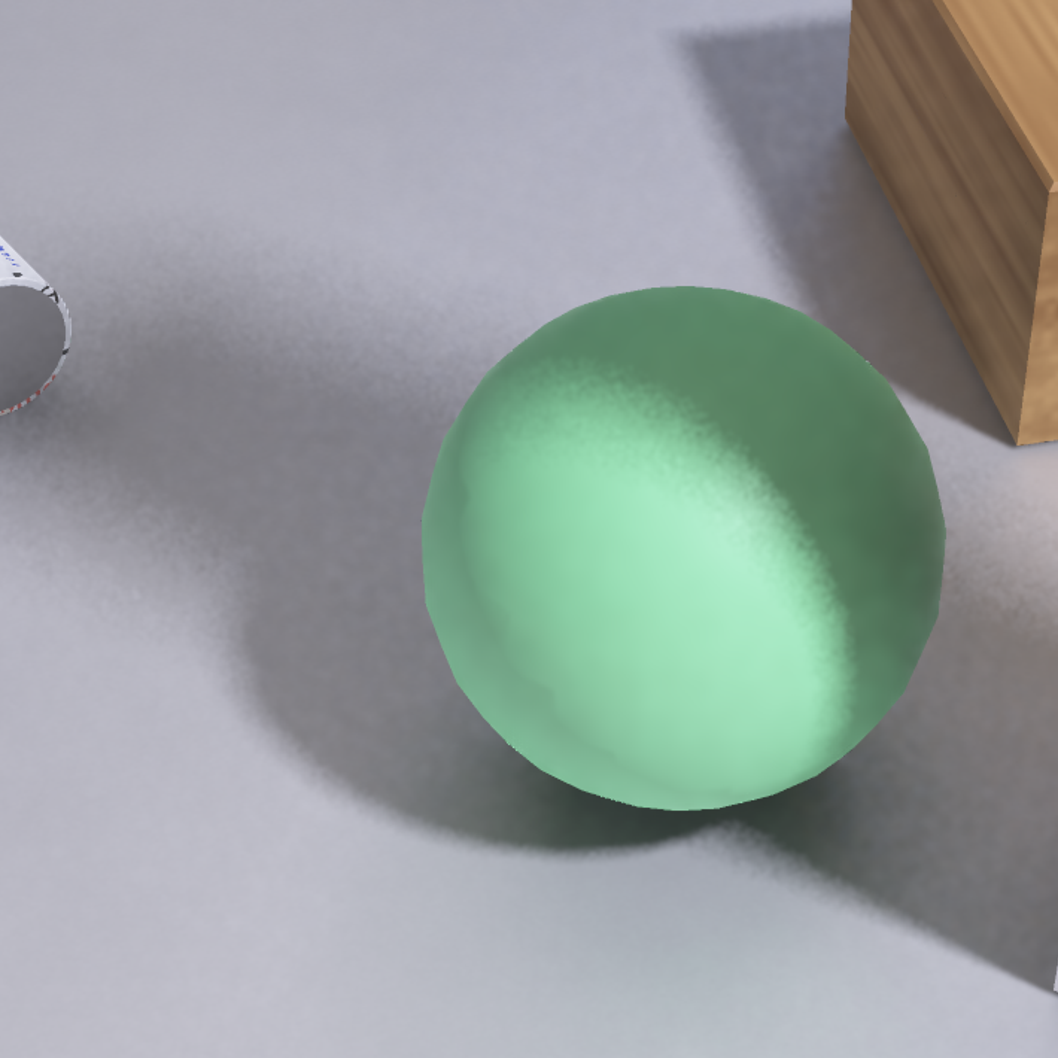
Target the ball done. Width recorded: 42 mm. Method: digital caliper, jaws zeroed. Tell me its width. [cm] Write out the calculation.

True span: about 4.2 cm (as stated)
No estimate is needed, so the answer is 4.2 cm.
